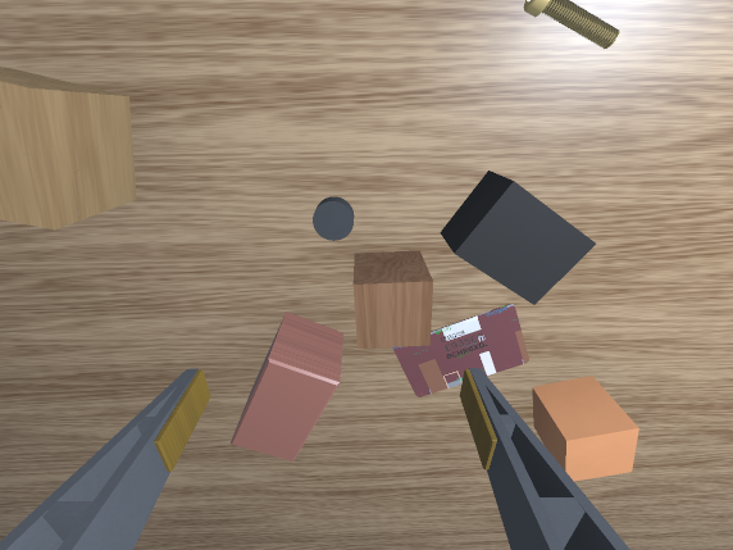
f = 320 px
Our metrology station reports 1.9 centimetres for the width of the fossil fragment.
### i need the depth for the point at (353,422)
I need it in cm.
approx. 25.8 centimetres

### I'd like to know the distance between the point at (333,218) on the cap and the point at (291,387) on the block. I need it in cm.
approx. 9.5 centimetres

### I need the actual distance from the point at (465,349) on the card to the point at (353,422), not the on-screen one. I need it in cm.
approx. 10.8 centimetres

